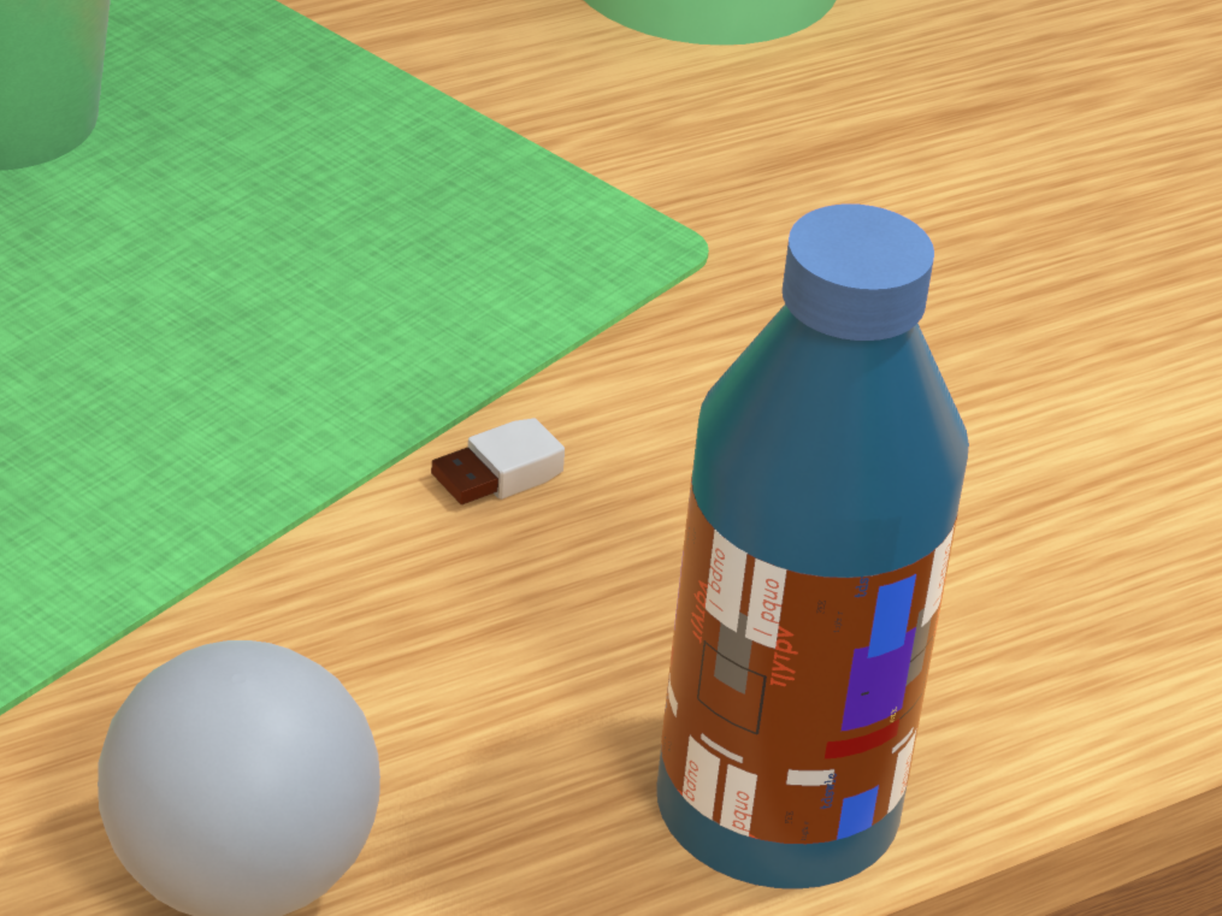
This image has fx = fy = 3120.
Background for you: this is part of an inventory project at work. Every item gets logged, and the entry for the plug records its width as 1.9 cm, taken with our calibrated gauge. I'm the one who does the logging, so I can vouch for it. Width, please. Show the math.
Real span = 1.9 cm (given)
No estimate is needed, so the answer is 1.9 cm.
